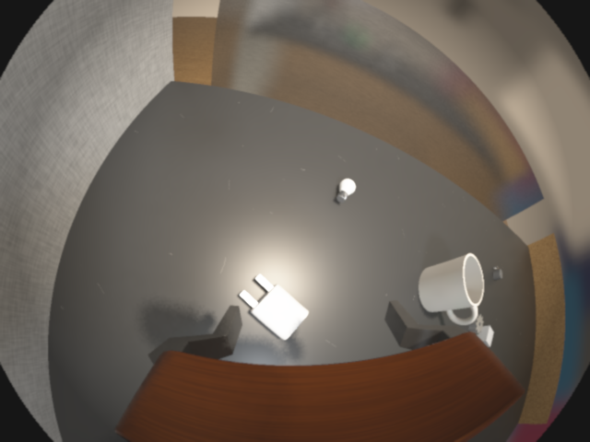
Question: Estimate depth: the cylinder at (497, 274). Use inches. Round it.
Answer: 13 in

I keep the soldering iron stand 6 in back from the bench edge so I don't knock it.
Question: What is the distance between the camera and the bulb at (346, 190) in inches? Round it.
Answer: 10 in

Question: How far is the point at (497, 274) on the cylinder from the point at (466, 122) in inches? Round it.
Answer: 20 in

